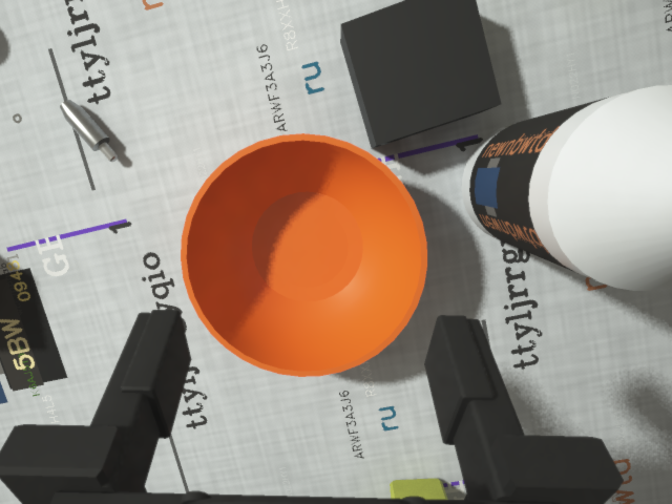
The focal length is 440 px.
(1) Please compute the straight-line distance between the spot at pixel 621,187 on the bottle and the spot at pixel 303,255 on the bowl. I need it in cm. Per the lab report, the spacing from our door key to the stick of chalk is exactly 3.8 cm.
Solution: 15.6
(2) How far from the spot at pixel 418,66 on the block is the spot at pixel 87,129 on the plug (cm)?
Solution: 17.5
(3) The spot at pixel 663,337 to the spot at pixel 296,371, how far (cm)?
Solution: 20.7
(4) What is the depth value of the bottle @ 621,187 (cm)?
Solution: 13
